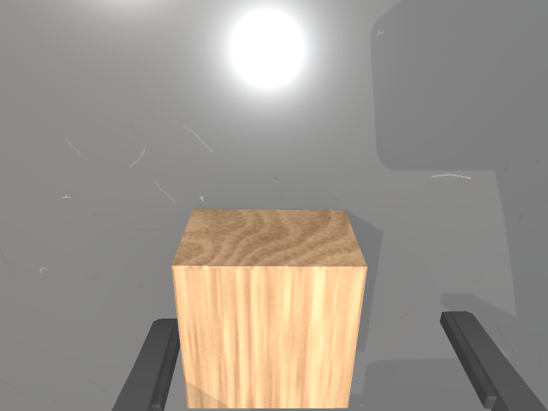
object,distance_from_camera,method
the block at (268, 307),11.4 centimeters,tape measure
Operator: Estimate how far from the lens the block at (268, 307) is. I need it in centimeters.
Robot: 11.4
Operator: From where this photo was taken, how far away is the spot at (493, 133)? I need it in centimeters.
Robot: 13.1
